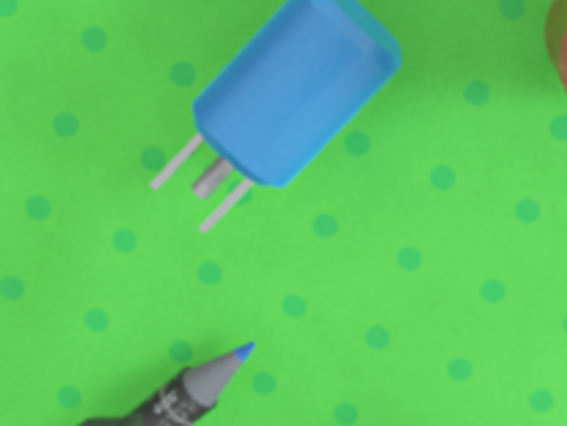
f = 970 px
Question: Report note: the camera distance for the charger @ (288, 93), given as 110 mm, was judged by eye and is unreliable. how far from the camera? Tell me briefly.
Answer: 183 mm, roughly.

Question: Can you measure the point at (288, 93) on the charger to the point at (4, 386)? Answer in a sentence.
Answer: My estimate is 108 mm.

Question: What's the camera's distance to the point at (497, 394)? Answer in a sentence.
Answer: It's 221 mm away.

